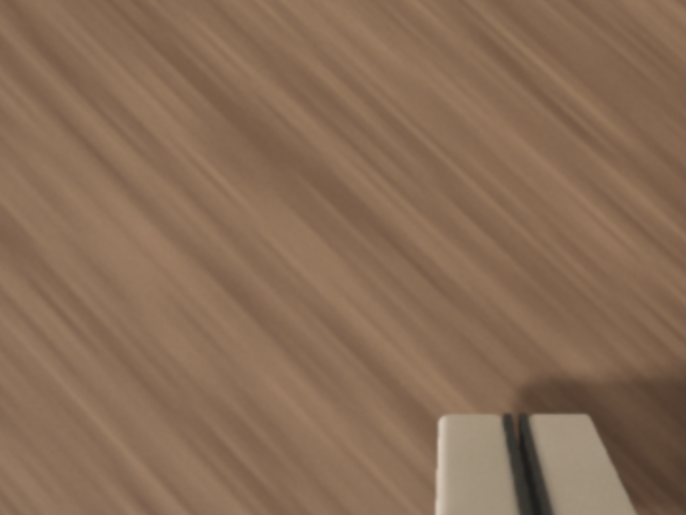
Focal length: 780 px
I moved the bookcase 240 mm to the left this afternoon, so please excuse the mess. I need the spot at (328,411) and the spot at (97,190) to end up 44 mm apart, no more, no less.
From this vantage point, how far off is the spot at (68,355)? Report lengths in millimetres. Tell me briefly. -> 142 mm, roughly.
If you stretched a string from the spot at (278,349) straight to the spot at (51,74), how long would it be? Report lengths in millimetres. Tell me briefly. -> About 69 mm, straight-line.
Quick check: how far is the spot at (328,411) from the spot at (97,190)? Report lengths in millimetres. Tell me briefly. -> Just about 59 mm.
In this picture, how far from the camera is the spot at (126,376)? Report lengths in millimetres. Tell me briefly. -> It's about 140 mm away.
